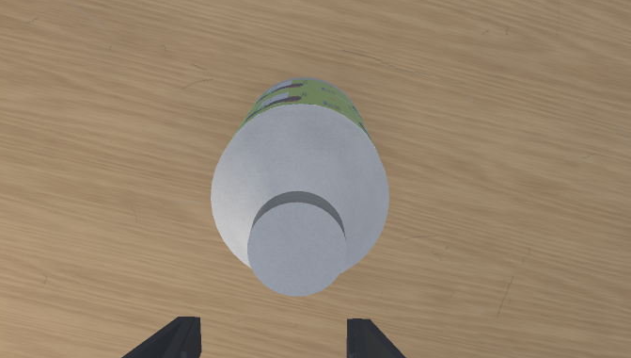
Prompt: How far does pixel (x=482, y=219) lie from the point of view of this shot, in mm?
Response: It's roughly 398 mm from the lens.

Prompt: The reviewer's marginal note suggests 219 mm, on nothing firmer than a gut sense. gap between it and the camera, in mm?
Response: Roughly 398 mm.

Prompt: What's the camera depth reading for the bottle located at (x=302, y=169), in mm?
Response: Roughly 228 mm.

